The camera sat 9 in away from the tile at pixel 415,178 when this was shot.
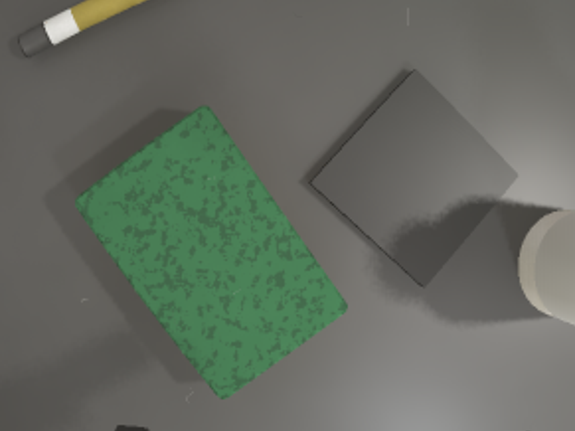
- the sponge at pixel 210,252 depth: 8 in
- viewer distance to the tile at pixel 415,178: 9 in
